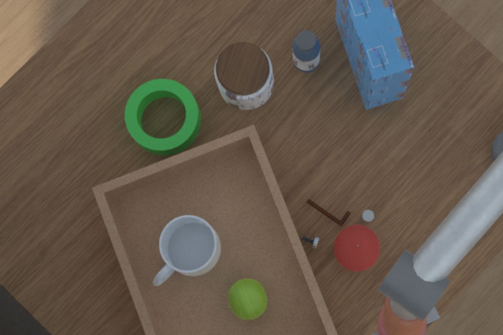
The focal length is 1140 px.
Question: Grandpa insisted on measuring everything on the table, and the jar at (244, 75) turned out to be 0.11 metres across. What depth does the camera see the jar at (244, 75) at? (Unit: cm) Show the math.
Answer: Physical size: about 11.0 cm (your figure)
Endpoints: (216, 79), (272, 71)
Apparent size = sqrt((272 - 216)^2 + (79 - 71)^2) = 57 px
Distance = focal length * physical size / apparent size = 1140 * 11.0 / 57 = 220.0 cm
